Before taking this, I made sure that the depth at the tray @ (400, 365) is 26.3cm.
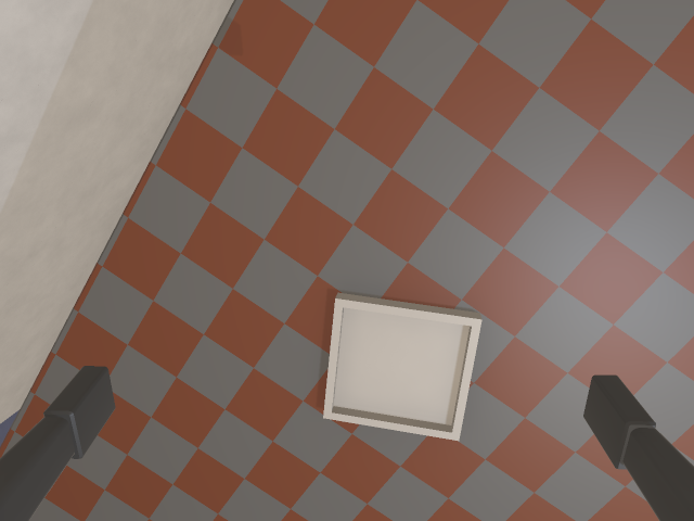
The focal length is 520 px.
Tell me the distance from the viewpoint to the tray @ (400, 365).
26.3cm
